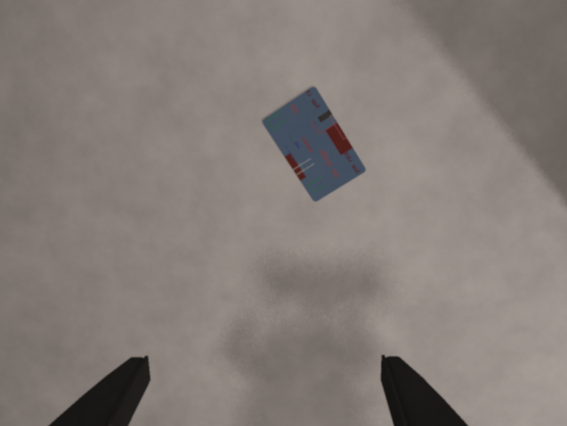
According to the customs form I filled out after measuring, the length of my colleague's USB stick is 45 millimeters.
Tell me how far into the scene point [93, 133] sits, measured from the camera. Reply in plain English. The camera sees point [93, 133] at a depth of 418 millimeters.
